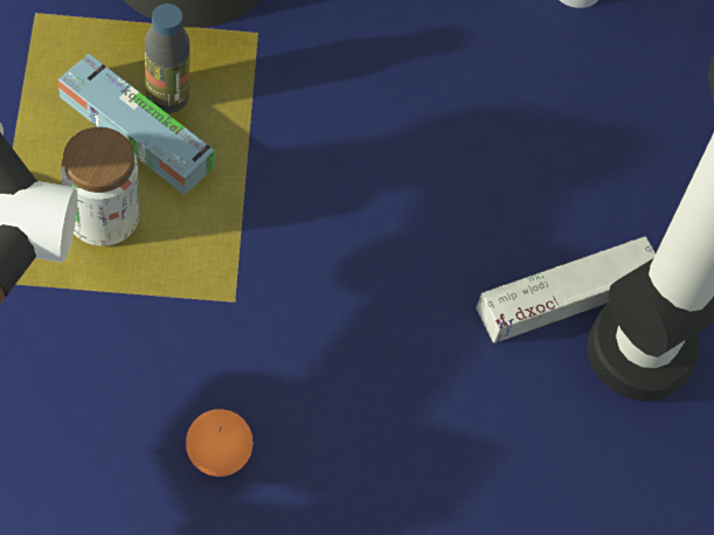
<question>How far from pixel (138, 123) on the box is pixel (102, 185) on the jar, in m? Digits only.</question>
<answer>0.15</answer>
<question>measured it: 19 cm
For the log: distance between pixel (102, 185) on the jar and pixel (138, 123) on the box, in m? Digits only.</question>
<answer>0.19</answer>
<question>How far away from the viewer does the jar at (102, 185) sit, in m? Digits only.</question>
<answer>1.89</answer>
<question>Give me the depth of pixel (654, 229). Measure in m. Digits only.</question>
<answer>2.12</answer>
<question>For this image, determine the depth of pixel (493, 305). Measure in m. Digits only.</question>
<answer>1.99</answer>
